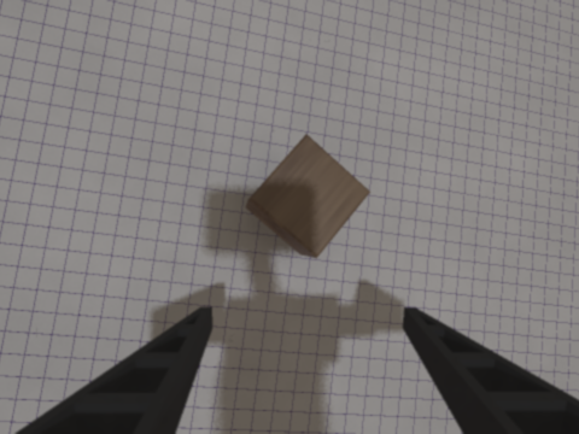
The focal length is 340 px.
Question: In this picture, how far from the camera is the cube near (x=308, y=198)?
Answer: Approx. 15.5 cm.

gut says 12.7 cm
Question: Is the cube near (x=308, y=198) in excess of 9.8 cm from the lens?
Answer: Yes.

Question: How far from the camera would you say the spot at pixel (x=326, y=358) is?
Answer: Approx. 19.3 cm.

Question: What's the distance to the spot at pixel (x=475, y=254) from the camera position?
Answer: Approx. 21.4 cm.

